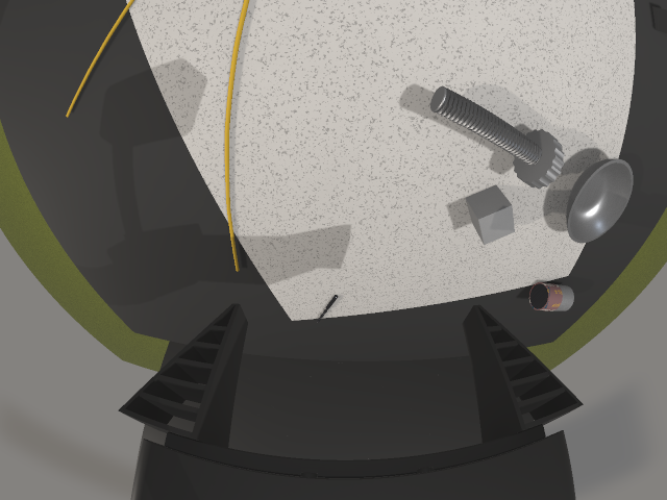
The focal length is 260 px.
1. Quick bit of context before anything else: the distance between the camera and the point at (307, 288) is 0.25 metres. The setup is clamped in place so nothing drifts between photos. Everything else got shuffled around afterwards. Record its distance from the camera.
0.25 metres
